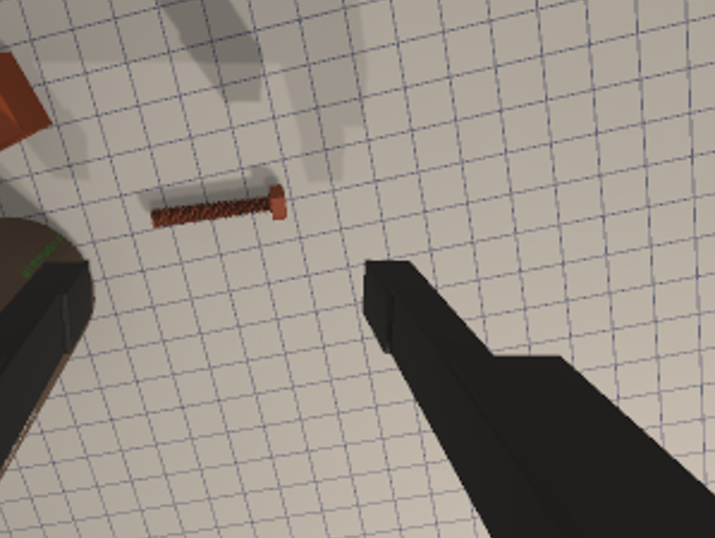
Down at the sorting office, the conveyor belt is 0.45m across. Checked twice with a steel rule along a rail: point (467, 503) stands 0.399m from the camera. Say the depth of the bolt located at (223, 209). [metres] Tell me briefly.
That's 0.28m.
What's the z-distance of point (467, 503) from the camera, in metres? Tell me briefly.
It's 0.399m.
